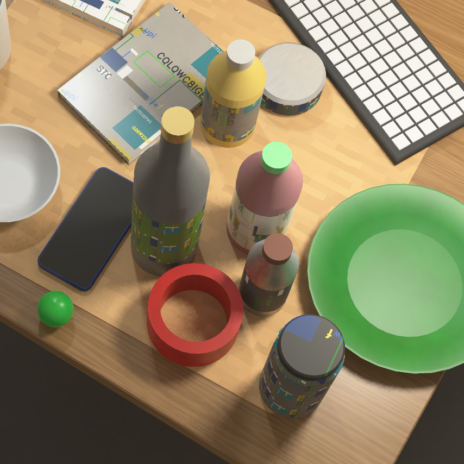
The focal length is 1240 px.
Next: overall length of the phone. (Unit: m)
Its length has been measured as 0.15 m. 0.15 m.
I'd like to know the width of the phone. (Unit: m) 0.07 m.
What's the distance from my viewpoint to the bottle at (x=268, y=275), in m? 1.34 m.
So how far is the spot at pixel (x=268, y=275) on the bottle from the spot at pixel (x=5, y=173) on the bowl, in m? 0.36 m.
